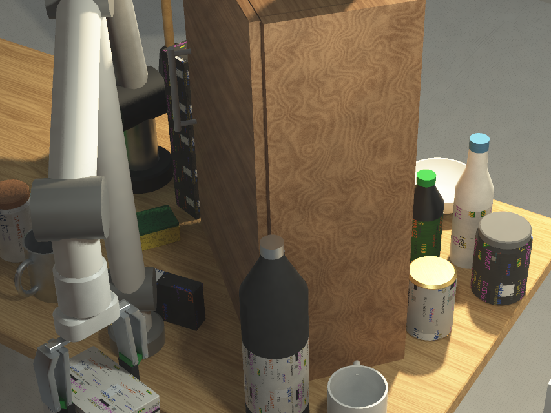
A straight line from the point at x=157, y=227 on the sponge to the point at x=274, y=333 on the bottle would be 19.7 inches long.
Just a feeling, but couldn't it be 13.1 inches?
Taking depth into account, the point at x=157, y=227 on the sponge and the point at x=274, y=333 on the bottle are 19.7 inches apart.
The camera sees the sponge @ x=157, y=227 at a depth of 73.3 inches.
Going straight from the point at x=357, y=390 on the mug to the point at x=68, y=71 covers 24.5 inches.
